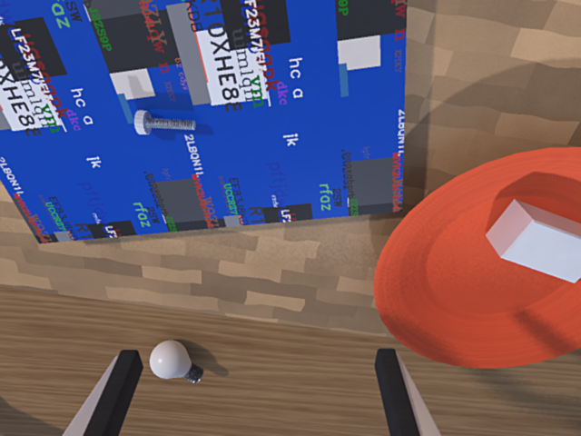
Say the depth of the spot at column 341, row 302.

Approximately 0.29 m

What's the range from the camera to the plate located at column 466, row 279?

Approximately 0.267 m

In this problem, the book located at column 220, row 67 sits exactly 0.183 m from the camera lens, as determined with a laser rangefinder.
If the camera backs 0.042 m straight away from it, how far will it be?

0.225 m

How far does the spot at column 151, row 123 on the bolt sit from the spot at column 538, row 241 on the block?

Approximately 0.224 m

